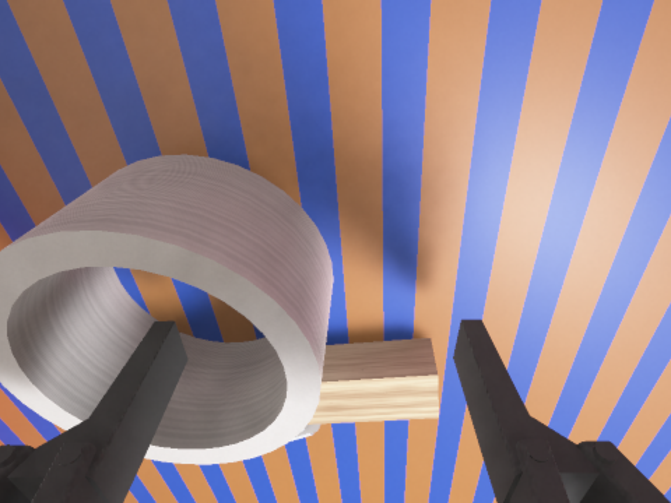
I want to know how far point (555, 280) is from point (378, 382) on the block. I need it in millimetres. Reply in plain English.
Around 78 mm.
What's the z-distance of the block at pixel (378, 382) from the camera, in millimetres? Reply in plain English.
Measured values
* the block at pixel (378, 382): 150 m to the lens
About 150 mm, going by the photo. Is 150 m a typo?
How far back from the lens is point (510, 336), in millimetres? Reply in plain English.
About 158 mm.
